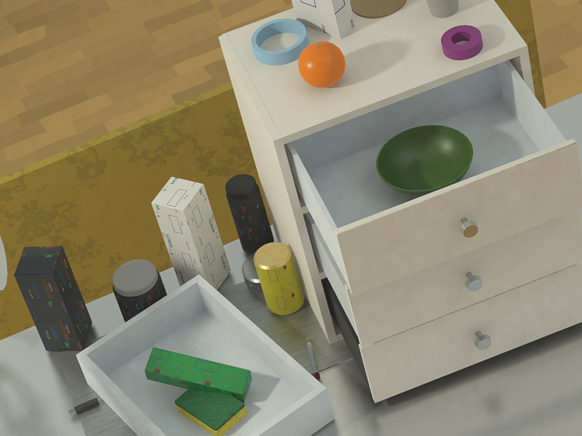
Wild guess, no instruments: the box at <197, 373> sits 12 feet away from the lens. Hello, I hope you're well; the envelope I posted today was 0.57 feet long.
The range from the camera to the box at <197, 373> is 11 feet.
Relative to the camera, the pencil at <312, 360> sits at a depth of 11 feet.
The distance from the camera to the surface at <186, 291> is 11 feet.
